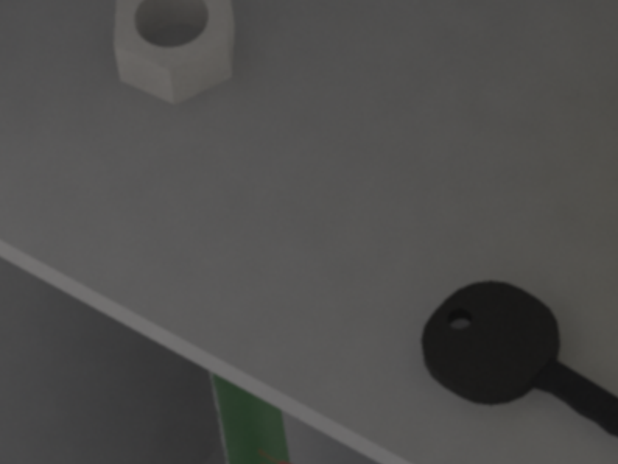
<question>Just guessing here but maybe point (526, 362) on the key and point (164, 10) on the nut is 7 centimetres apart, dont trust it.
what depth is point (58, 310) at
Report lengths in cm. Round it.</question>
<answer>roughly 111 centimetres</answer>
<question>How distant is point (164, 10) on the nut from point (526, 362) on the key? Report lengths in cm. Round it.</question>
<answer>roughly 10 centimetres</answer>
